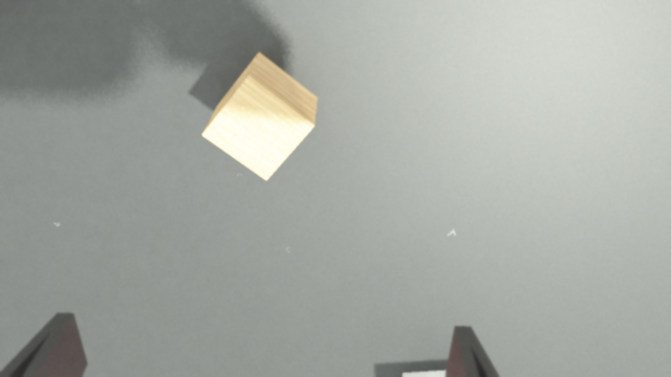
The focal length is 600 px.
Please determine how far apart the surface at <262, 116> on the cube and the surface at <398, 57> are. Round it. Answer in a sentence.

As the crow flies, the surface at <262, 116> on the cube to the surface at <398, 57> is 5 cm.

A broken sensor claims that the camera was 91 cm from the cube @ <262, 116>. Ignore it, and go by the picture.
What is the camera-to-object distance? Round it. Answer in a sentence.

Seen from the camera, the cube @ <262, 116> lies at a depth of 19 cm.

